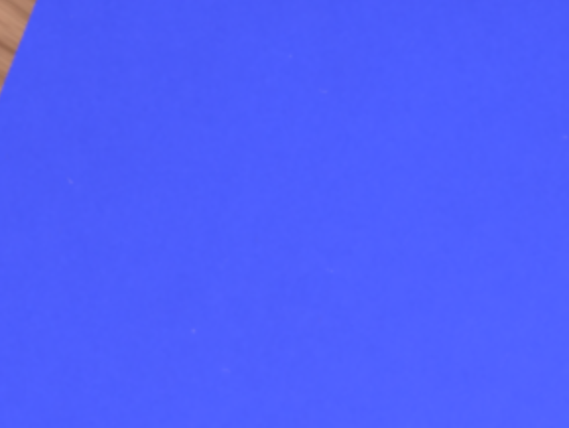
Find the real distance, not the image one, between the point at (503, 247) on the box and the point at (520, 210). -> Around 8 mm
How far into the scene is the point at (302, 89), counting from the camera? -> Around 197 mm
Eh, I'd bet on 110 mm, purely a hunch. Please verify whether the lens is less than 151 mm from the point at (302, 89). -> No
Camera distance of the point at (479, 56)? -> Around 188 mm
